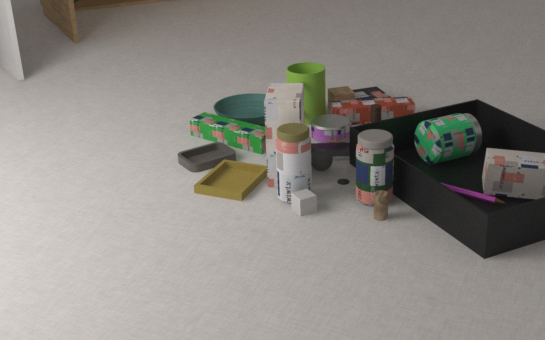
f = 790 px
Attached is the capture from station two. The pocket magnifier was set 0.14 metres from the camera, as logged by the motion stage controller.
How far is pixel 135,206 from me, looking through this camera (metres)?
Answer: 1.4 metres
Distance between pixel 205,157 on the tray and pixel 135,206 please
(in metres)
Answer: 0.23 metres
